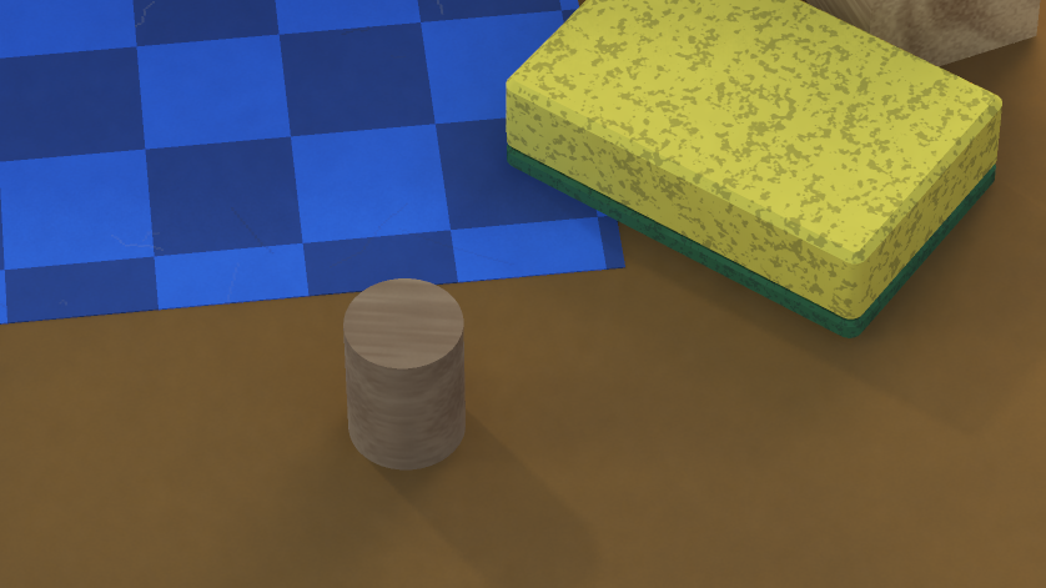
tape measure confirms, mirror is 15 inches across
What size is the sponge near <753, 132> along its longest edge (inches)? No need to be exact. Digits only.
4
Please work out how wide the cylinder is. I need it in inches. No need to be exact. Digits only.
1
